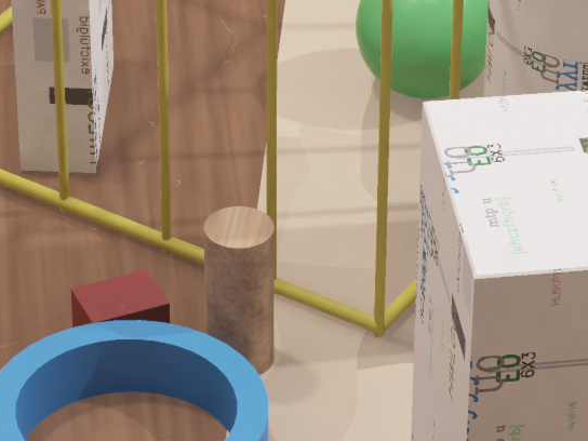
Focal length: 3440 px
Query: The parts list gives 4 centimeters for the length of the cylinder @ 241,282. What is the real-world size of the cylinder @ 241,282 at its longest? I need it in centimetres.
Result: 4
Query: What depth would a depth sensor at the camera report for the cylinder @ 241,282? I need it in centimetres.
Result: 91.7
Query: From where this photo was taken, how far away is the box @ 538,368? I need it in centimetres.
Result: 80.2
